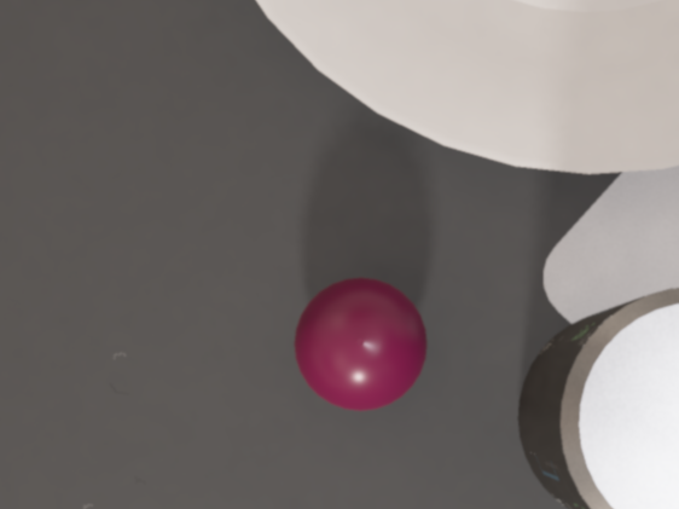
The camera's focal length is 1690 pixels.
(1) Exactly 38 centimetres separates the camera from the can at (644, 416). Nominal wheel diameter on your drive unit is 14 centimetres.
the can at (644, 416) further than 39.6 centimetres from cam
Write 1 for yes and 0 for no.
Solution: 0
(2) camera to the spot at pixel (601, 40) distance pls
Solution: 49.7 centimetres
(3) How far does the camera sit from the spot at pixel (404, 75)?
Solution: 48.6 centimetres
